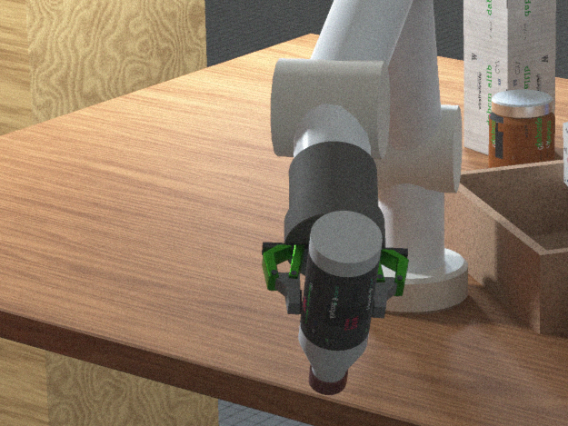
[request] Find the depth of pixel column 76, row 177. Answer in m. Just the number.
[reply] 2.9
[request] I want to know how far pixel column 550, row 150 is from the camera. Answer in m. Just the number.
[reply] 2.76
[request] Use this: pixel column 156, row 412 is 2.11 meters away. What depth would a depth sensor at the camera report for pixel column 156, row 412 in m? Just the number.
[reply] 2.11
